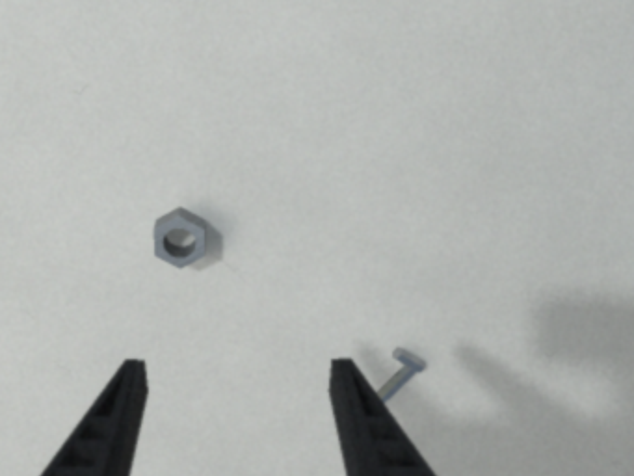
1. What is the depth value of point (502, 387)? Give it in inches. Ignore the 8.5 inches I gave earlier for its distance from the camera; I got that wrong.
10.5
